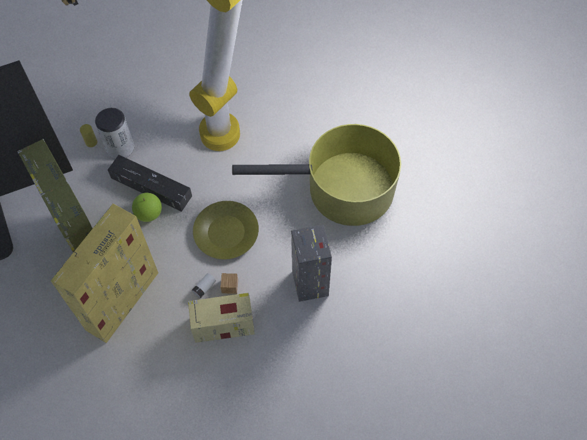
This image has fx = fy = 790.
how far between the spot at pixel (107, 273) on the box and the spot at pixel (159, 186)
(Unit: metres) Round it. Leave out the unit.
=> 0.3
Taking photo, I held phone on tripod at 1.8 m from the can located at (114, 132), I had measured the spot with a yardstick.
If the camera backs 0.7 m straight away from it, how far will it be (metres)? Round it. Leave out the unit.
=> 2.5
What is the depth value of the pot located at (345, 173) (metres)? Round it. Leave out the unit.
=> 1.9
